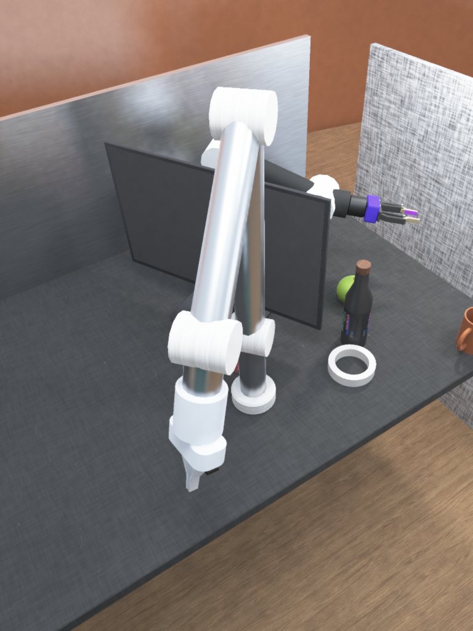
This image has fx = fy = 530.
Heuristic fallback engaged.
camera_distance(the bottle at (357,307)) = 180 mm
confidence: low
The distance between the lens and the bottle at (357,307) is 1160 mm.
